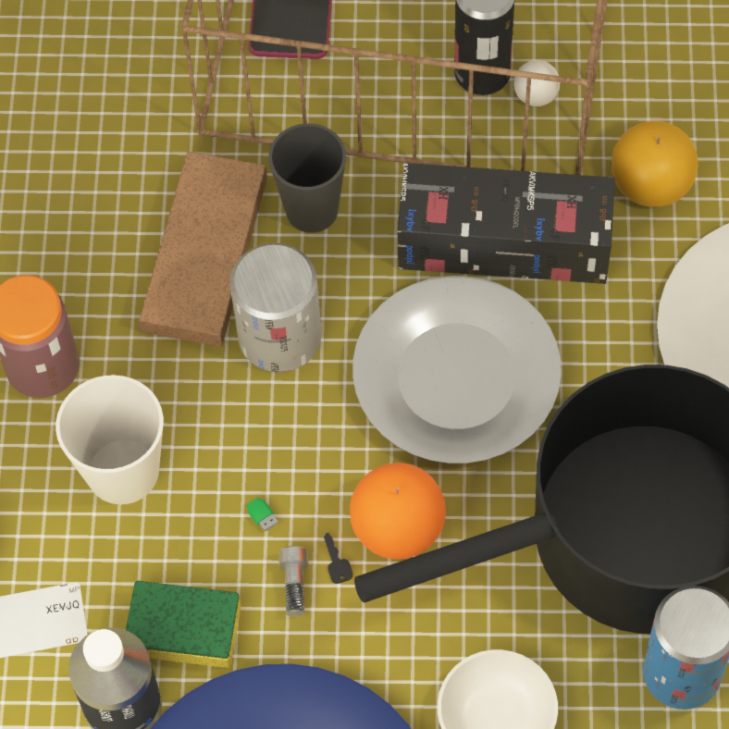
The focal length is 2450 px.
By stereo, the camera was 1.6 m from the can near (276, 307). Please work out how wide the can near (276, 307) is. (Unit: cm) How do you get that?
Distance = 160.0 cm (as stated)
Edge pixels: (234, 311), (318, 303)
Size in the image = √((318 - 234)² + (311 - 303)²) = 84 px
Physical size = distance · size in the image / focal length = 160.0 · 84 / 2450 = 5.5 cm
